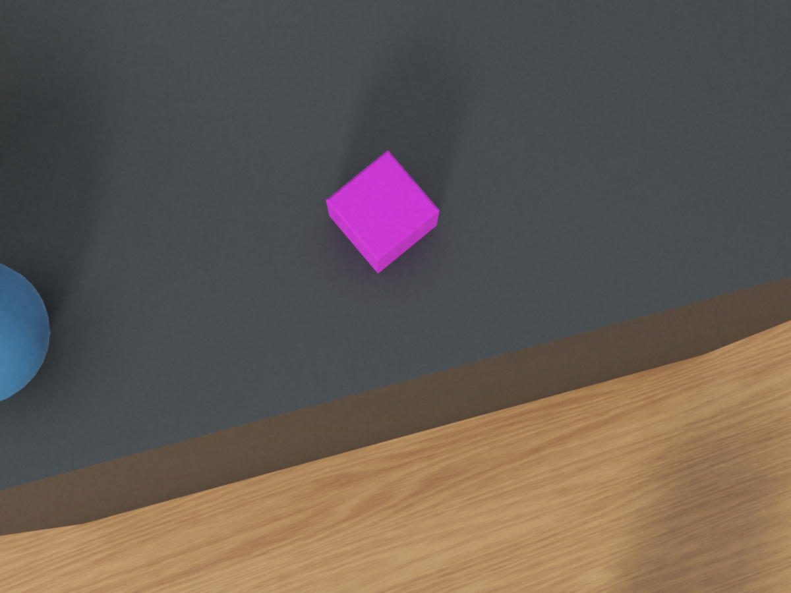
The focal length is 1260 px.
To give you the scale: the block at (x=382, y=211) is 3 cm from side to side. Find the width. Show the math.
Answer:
Real size: about 3.0 cm (given)
No estimate is needed, so the answer is 3.0 cm.
